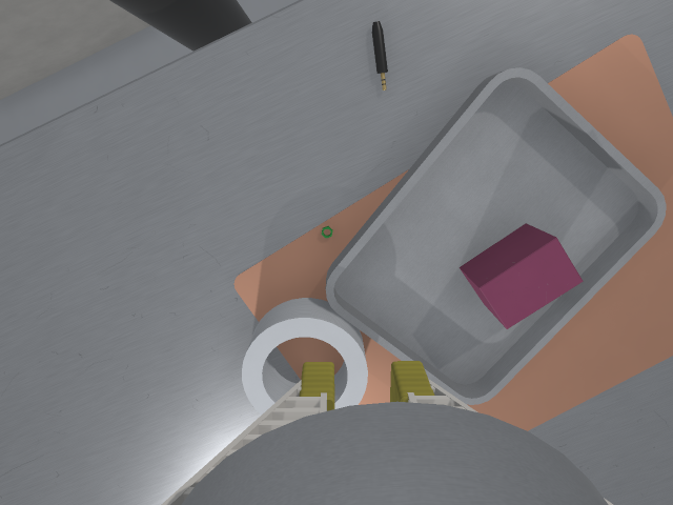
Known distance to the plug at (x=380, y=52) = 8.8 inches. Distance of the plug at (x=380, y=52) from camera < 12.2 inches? Yes.
